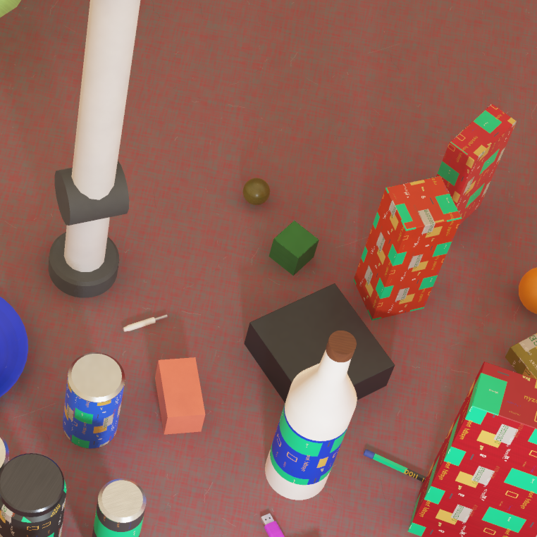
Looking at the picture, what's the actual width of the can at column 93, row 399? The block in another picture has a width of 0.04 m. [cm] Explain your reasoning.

Depth ≈ 196.7 cm
Edge pixels: (65, 397), (121, 404)
Span in the image = √((121 − 65)² + (404 − 397)²) = 56 px
Focal length ≈ 1710 px
Real span = depth × span in the image / focal length = 196.7 × 56 / 1710 = 6.4 cm
